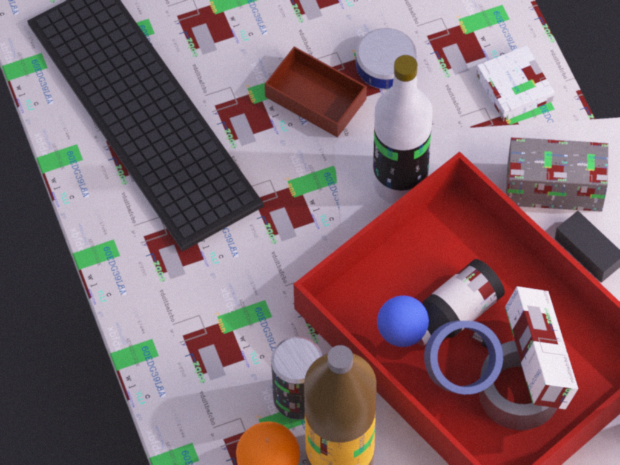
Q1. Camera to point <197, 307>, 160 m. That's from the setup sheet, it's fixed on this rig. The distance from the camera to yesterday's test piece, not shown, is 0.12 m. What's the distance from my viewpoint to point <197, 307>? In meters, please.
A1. That 160 m doesn't fit this picture. I'd estimate 3.23 m.

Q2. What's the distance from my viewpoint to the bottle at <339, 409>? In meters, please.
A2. 2.89 m

